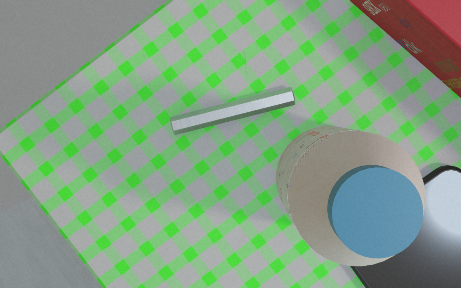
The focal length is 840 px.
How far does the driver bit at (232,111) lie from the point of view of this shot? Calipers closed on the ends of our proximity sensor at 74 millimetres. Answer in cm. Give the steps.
Physical span ≈ 6.1 cm
Endpoints: (171, 126), (294, 95)
Span in pixels = √((294 − 171)² + (126 − 95)²) = 127 px
Depth = focal length × physical span ÷ span in pixels = 840 × 6.1 ÷ 127 = 40.3 cm
